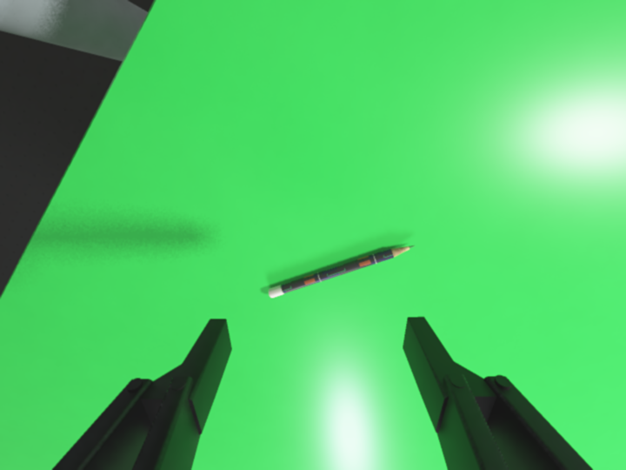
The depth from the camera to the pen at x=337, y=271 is 233 mm.
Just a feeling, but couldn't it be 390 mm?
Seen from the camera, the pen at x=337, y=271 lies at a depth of 233 mm.
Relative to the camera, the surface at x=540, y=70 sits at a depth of 175 mm.
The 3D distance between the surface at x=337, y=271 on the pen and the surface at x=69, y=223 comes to 230 mm.
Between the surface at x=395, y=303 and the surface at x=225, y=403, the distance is 241 mm.
